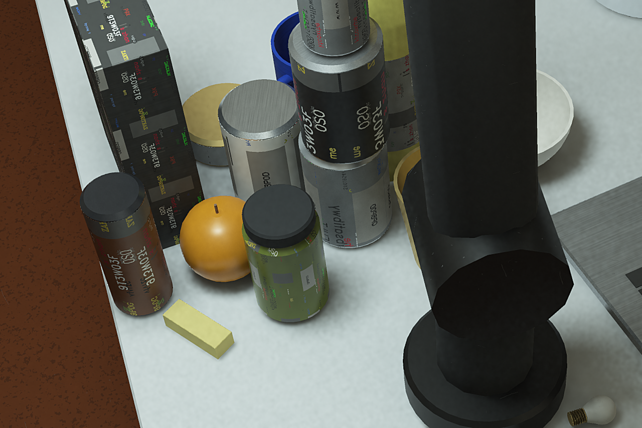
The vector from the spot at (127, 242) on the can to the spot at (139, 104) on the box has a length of 11 cm.
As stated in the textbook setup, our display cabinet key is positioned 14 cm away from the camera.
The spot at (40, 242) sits 215 cm from the camera.
